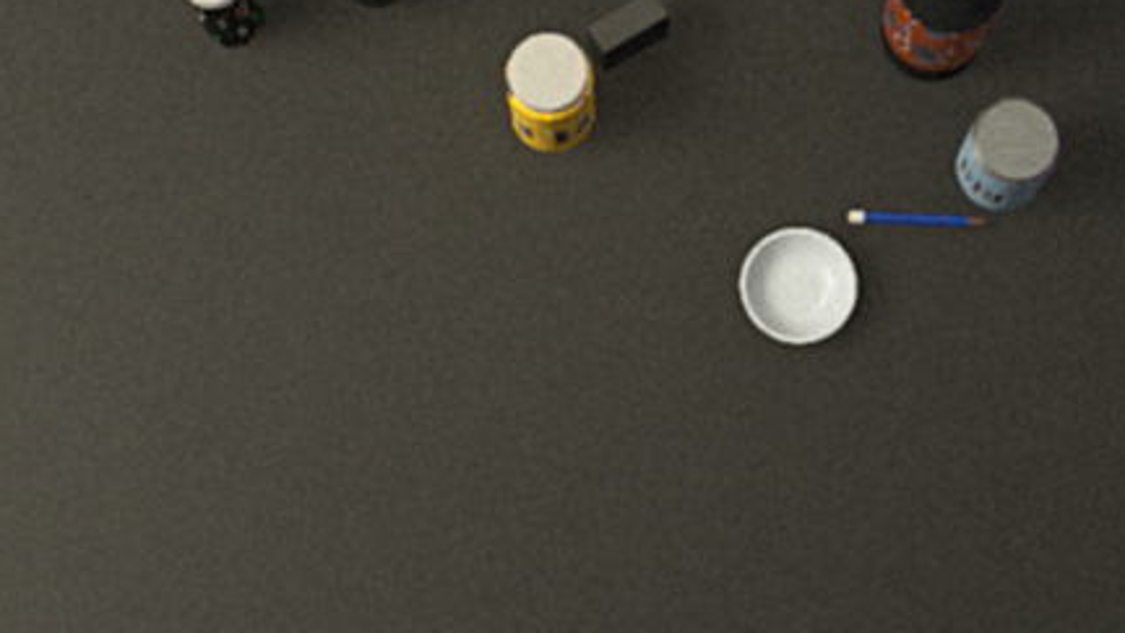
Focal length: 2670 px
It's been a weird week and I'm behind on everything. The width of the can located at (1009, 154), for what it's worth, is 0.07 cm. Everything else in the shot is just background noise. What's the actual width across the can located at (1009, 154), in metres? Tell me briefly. About 0.07m, going by the photo. Is 0.07 cm a typo?
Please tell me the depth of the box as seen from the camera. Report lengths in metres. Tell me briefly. Looks like 2.28m.
